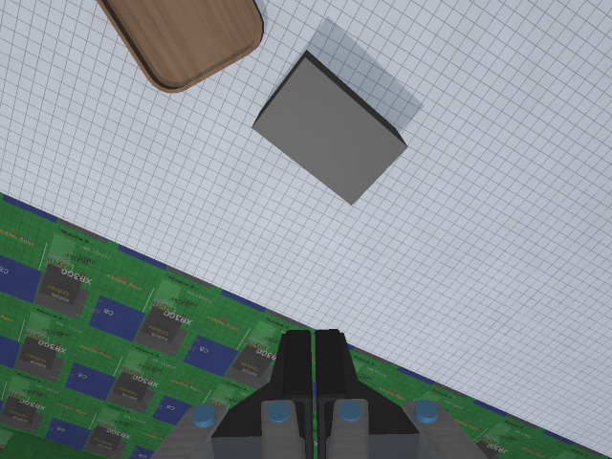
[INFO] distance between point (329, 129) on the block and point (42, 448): 1.853 m
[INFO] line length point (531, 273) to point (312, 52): 0.287 m
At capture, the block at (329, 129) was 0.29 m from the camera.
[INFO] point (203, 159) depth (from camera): 0.354 m
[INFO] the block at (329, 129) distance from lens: 0.29 m
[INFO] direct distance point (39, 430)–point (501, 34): 1.935 m
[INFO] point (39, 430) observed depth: 1.585 m
